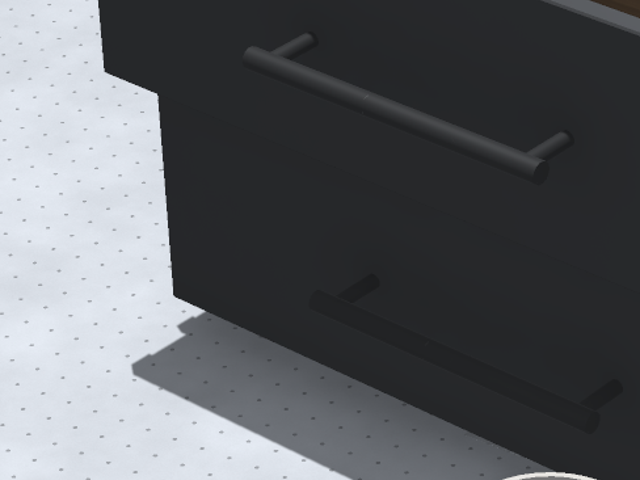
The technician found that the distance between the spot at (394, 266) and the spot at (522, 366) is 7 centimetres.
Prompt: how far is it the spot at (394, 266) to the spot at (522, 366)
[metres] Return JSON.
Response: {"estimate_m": 0.07}

